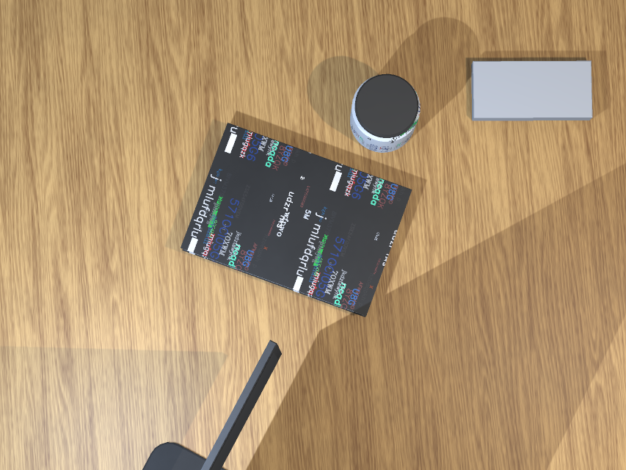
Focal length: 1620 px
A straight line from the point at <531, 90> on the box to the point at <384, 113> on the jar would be 22 cm long.
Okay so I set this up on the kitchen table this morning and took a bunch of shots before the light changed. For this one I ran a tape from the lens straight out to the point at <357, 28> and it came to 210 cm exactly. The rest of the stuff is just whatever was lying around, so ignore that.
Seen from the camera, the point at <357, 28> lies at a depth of 210 cm.
